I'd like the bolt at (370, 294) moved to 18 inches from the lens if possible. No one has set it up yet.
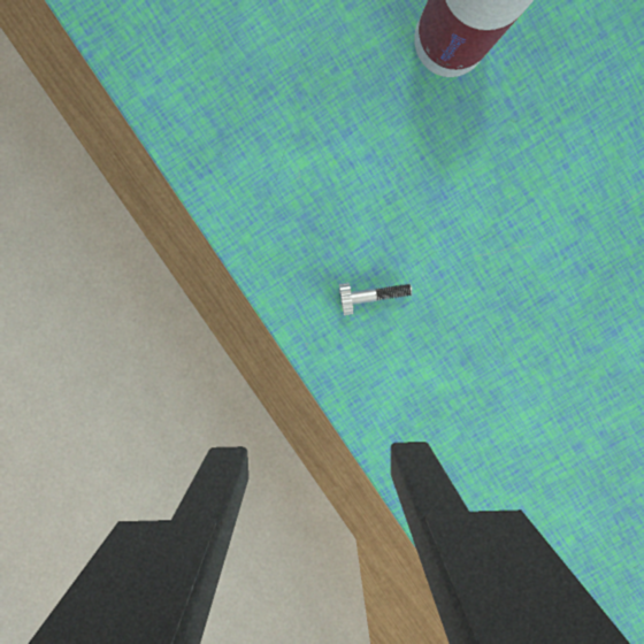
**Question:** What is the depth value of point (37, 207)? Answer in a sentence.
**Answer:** Along the camera's viewing axis, point (37, 207) is 33 inches out.

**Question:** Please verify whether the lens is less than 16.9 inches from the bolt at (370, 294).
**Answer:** yes

